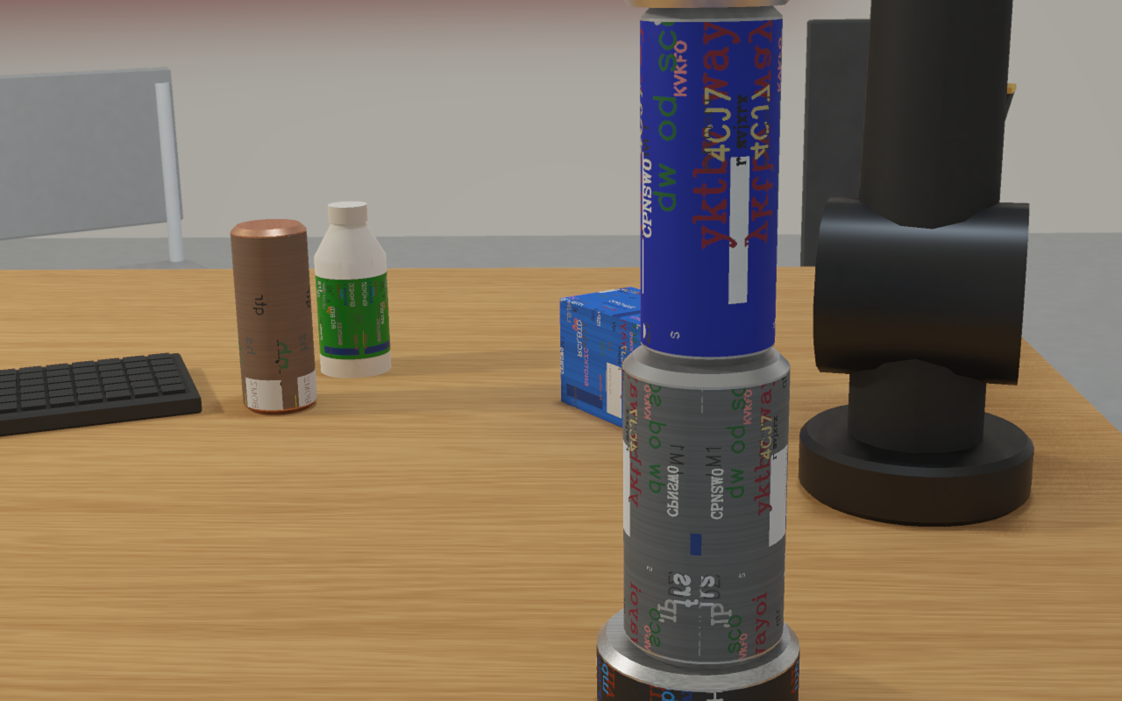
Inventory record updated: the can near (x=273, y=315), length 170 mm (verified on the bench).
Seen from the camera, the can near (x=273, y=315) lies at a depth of 1227 mm.
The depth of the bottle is 1344 mm.
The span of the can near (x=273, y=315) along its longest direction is 170 mm.
